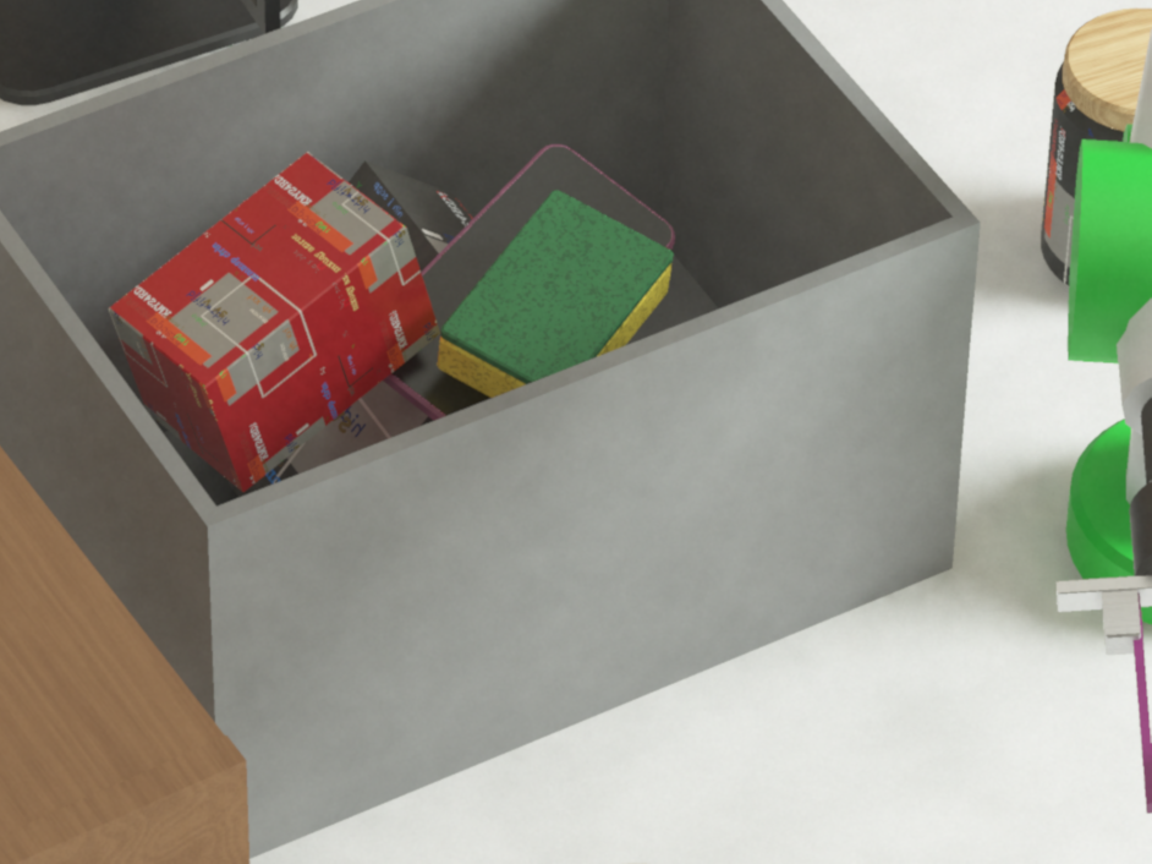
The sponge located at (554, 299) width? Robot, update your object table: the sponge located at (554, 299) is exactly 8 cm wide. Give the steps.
Real span = 8.0 cm (your figure)
No estimate is needed, so the answer is 8.0 cm.
